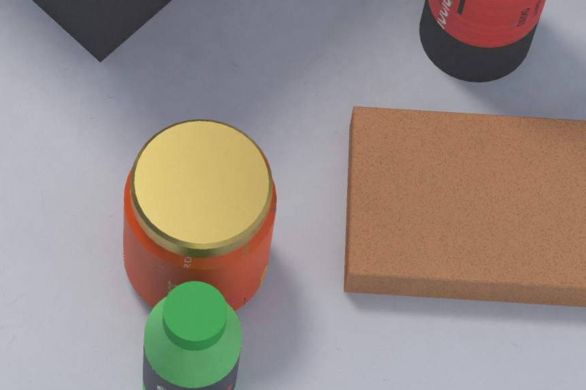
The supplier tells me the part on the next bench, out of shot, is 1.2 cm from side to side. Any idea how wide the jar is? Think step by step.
Depth ~ 122.6 cm
Endpoints: (124, 211), (274, 217)
Size in pixels = sqrt((274 - 124)**2 + (217 - 211)**2) = 150 px
Focal length ~ 2540 px
Physical size = depth * size in pixels / focal length = 122.6 * 150 / 2540 = 7.2 cm
